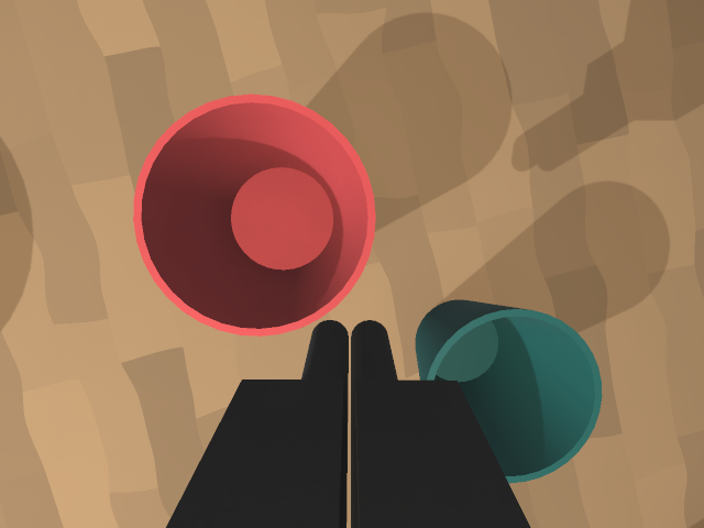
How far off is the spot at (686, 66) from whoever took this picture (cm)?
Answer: 25.3 cm
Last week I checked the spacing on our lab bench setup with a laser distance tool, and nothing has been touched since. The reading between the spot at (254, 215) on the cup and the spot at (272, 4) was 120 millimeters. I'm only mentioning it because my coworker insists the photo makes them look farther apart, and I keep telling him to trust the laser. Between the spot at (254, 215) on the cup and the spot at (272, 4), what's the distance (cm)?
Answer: 12 cm
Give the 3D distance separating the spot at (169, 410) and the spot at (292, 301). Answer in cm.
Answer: 13.2 cm
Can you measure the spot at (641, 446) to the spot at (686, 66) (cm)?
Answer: 23.8 cm
